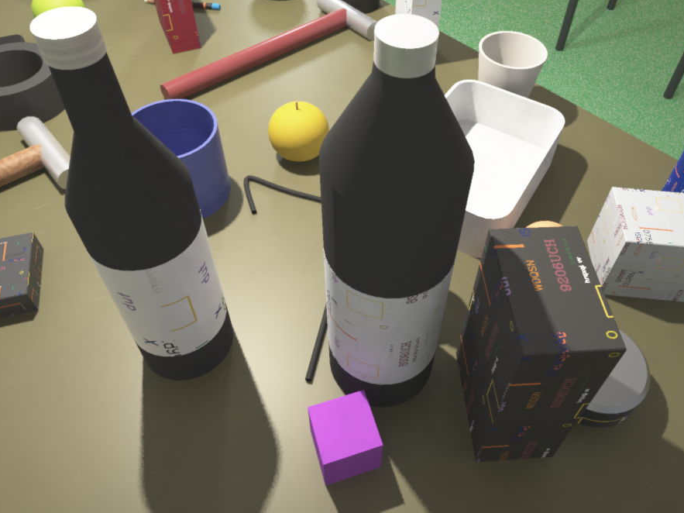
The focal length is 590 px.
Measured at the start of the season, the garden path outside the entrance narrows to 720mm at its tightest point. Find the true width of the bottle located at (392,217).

Around 82mm

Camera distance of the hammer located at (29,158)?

Around 623mm

